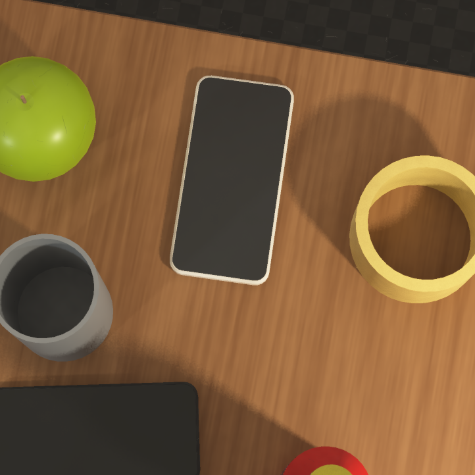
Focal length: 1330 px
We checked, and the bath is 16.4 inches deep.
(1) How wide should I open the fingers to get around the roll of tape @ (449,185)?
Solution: 3.9 inches
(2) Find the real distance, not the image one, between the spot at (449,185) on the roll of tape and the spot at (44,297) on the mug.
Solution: 11.3 inches
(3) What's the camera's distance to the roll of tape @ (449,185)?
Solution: 35.7 inches
